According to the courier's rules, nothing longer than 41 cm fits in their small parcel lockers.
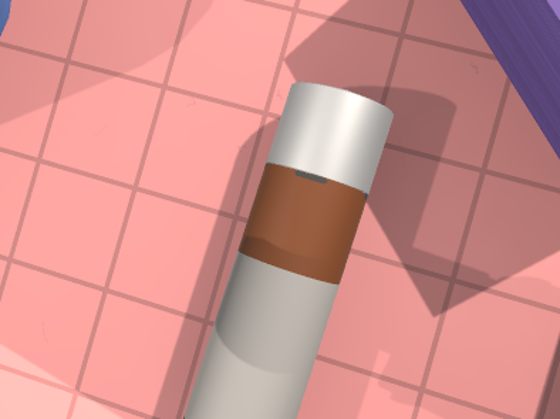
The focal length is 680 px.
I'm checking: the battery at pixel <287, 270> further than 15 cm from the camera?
no
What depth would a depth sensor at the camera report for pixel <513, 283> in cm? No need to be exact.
14 cm
